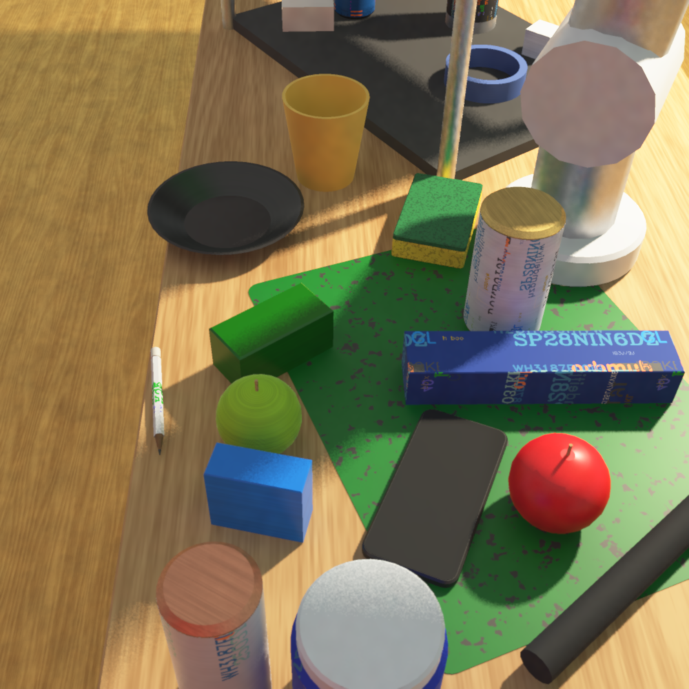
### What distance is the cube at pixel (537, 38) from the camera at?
106.4 cm

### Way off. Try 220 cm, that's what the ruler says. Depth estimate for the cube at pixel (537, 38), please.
220 cm

